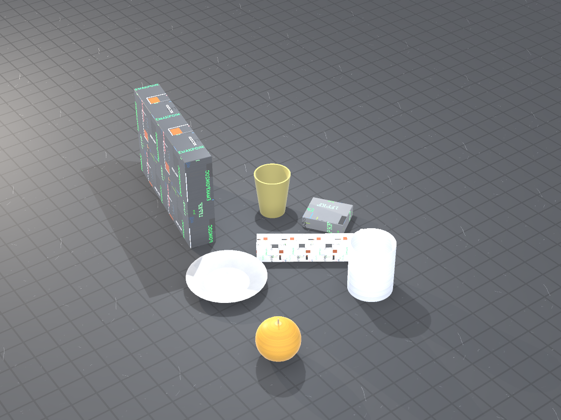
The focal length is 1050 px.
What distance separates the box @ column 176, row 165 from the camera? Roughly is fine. 2 m
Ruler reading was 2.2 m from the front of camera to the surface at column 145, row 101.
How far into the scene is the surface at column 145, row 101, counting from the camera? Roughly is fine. 2.2 m
